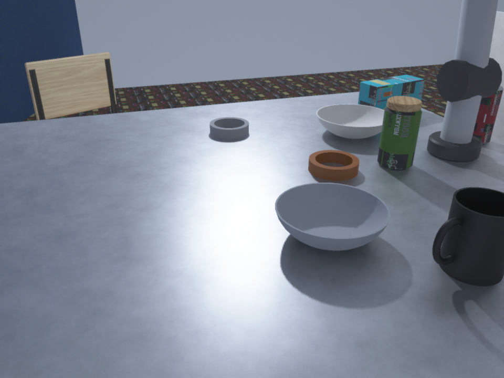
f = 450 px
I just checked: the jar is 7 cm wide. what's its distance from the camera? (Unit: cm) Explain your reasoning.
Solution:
Real size: about 7.0 cm, as given
Edge pixels: (382, 130), (417, 135)
Apparent size = sqrt((417 - 382)^2 + (135 - 130)^2) = 35 px
Depth = focal length * real size / apparent size = 450 * 7.0 / 35 = 90.0 cm
